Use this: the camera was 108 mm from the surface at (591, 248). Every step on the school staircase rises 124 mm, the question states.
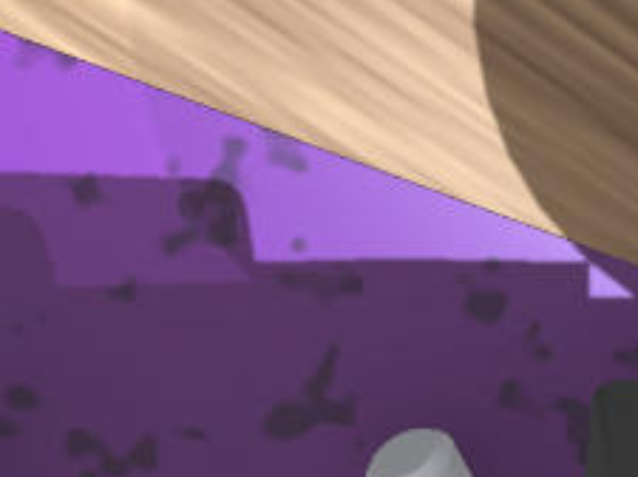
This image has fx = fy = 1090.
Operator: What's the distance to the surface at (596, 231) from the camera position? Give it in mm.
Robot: 107 mm.
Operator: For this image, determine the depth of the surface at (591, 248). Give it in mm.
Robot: 108 mm.
